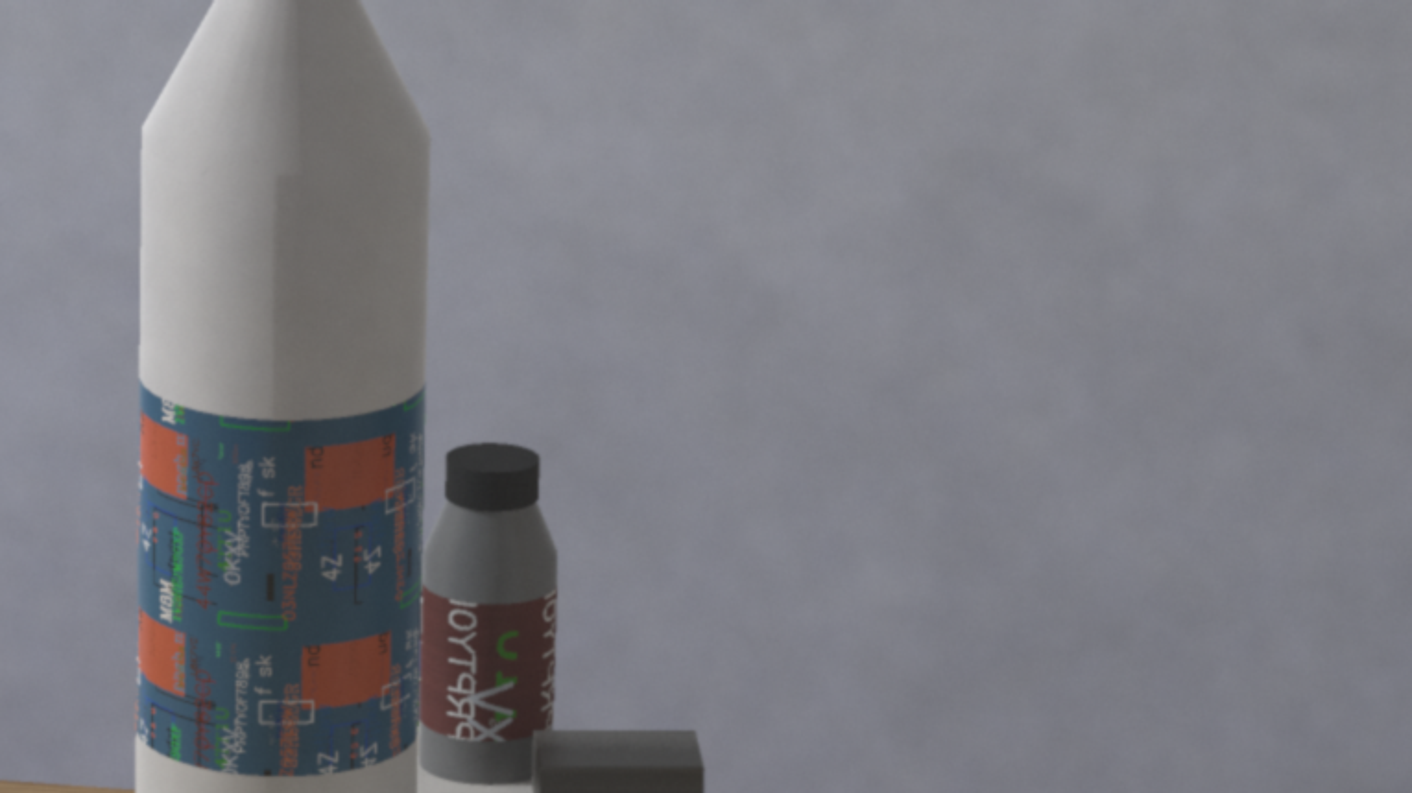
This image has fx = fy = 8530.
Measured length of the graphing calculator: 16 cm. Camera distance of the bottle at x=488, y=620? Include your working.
True size ≈ 10.9 cm
Edges: (485, 784), (492, 443)
Size in the image = √((492 − 485)² + (784 − 443)²) = 341 px
Depth = focal length × true size / size in the image = 8530 × 10.9 / 341 = 272.7 cm
